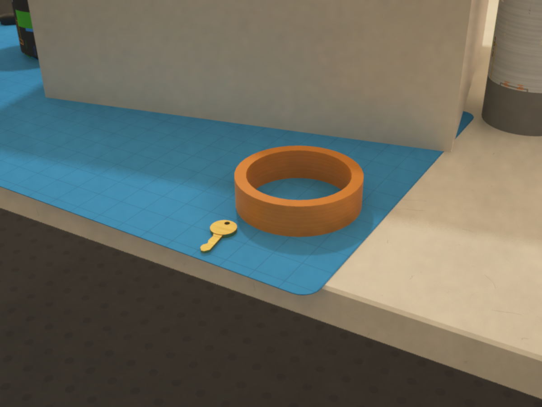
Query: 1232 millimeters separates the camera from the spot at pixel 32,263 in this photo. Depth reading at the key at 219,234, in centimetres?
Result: 38.3 centimeters
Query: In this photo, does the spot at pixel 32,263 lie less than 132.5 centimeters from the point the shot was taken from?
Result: yes
